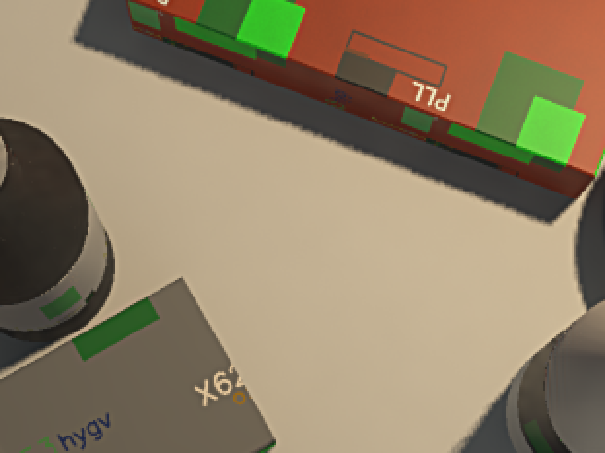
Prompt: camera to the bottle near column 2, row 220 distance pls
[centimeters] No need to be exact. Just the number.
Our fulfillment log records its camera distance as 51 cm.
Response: 51

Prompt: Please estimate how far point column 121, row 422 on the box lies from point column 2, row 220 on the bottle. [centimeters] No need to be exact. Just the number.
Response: 13

